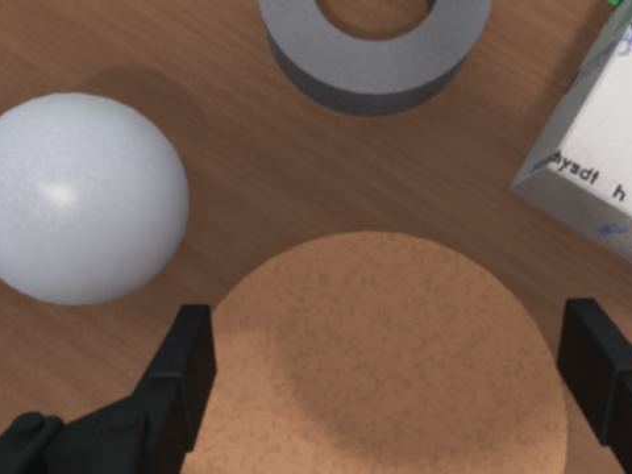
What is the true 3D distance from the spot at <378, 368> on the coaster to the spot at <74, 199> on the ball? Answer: roughly 83 millimeters
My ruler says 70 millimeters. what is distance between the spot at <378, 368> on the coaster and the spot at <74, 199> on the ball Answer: 70 millimeters
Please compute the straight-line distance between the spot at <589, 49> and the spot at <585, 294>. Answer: roughly 57 millimeters
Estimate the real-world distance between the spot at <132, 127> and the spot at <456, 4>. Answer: roughly 69 millimeters
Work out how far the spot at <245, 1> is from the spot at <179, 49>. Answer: roughly 19 millimeters
